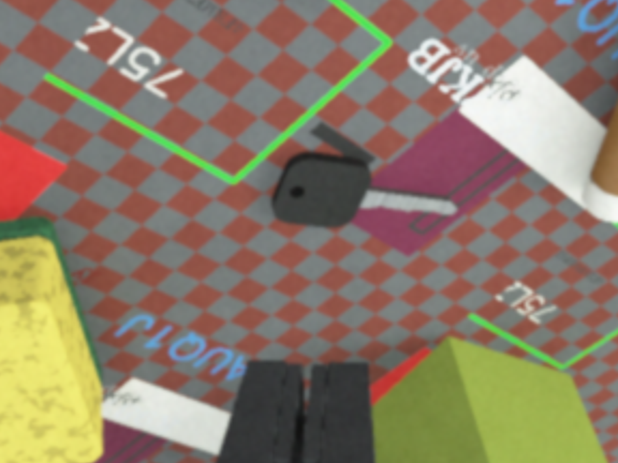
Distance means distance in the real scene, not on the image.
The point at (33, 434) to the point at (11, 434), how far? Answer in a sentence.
The distance is about 0.005 m.
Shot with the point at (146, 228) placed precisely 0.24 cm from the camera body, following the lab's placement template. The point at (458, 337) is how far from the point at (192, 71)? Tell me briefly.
approx 0.136 m
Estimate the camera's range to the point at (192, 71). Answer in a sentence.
It's 0.21 m away.
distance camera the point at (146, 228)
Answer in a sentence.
About 0.243 m, going by the photo. Is 0.24 cm a typo?
